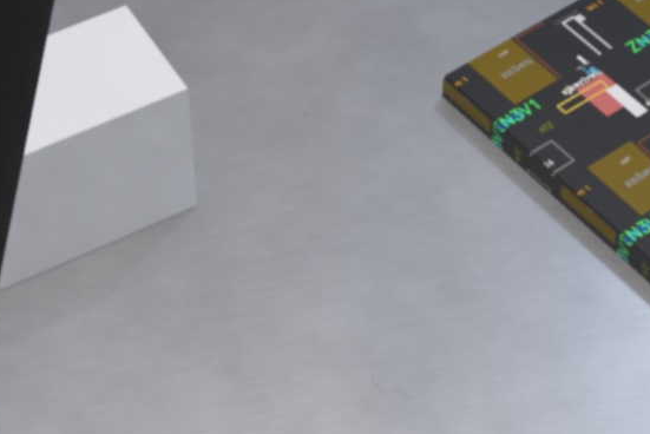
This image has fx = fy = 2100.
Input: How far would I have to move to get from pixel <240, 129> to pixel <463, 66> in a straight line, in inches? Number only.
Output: 3.7
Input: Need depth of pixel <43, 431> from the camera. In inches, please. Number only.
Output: 30
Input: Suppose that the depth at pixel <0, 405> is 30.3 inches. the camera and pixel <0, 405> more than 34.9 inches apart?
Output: No
